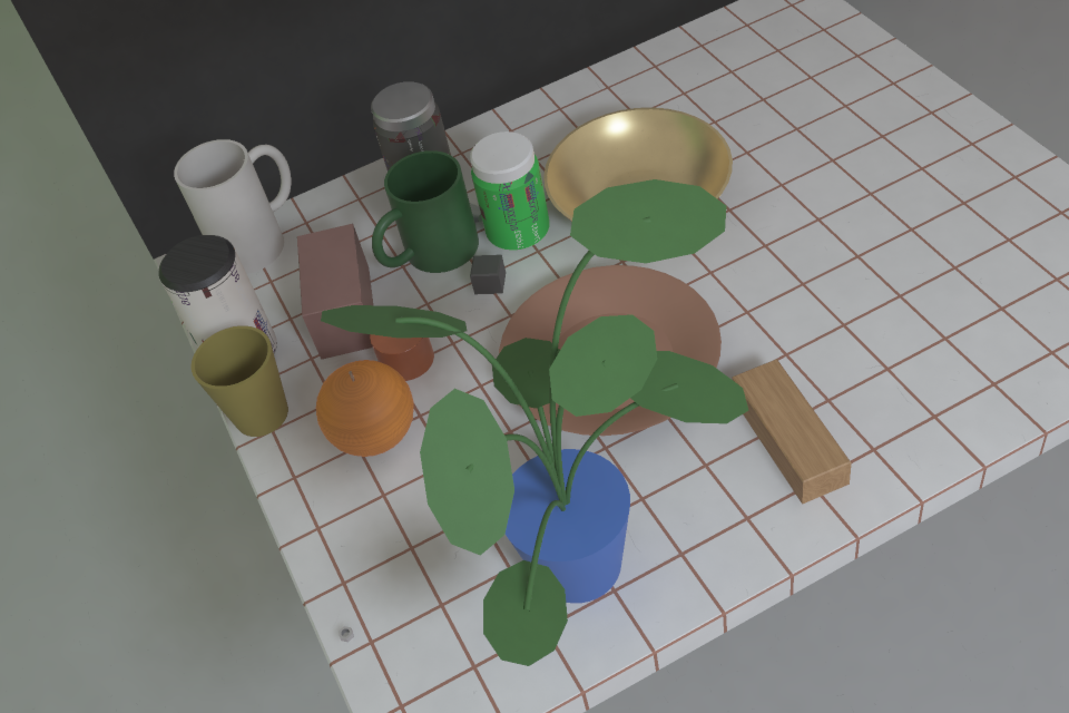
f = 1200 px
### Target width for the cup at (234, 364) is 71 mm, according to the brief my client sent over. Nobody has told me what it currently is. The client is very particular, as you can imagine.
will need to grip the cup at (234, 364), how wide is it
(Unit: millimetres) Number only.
62

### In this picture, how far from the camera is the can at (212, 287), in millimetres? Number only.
988

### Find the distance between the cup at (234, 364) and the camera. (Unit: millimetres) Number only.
1026

